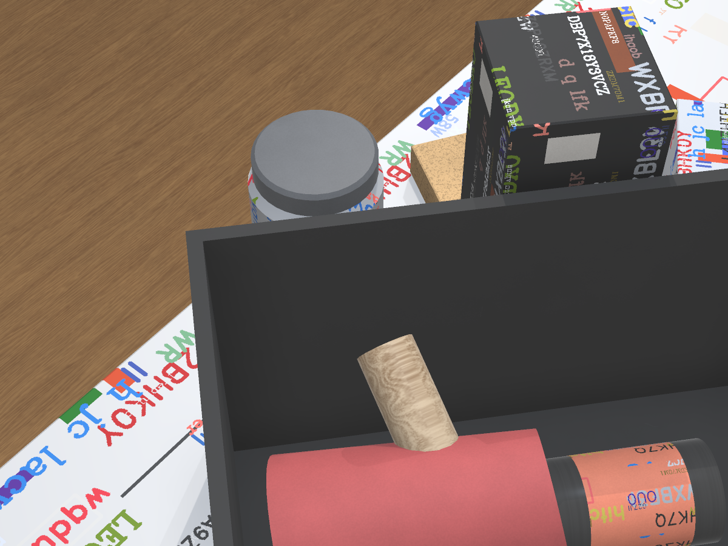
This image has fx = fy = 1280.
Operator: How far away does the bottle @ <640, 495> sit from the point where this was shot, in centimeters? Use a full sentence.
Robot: The distance from the camera to the bottle @ <640, 495> is 59.8 centimeters.
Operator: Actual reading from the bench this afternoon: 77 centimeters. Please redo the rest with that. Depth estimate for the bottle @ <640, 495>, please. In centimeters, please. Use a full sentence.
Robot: Relative to the camera, the bottle @ <640, 495> sits at a depth of 77 centimeters.
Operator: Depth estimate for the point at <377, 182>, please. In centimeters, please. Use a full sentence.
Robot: The distance between the lens and the point at <377, 182> is 80.2 centimeters.
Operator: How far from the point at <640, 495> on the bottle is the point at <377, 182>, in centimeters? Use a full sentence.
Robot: The 3D distance between the point at <640, 495> on the bottle and the point at <377, 182> comes to 25 centimeters.
